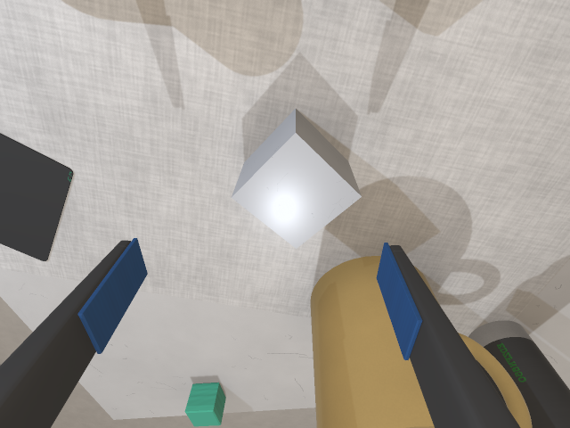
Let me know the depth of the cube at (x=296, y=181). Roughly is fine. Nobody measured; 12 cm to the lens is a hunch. 14 cm
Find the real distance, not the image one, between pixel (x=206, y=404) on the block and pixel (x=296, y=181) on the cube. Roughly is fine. 25 cm
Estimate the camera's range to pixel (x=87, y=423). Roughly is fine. 176 cm
